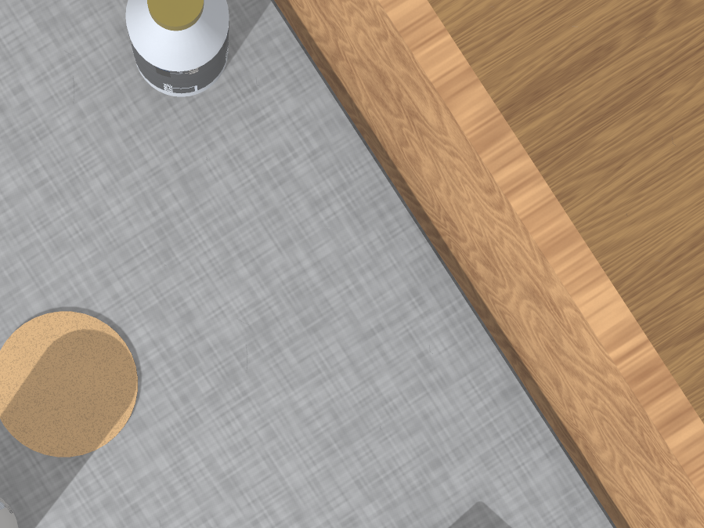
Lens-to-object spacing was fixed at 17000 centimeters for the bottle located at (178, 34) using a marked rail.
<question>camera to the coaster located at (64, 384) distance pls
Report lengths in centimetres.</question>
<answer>about 125.1 centimeters</answer>
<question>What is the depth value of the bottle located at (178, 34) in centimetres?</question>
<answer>That 17000 centimeters doesn't fit this picture. I'd estimate 113 centimeters.</answer>
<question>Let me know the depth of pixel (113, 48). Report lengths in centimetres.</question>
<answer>about 127 centimeters</answer>
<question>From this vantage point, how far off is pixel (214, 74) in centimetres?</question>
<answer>about 123.6 centimeters</answer>
